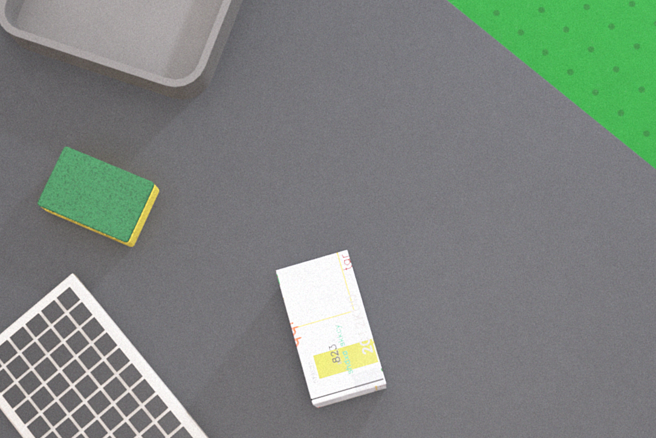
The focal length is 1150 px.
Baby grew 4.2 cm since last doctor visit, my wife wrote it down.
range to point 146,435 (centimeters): 104.7
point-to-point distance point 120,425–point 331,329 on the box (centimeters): 22.1
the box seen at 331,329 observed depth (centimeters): 100.5
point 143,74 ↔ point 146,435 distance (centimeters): 33.9
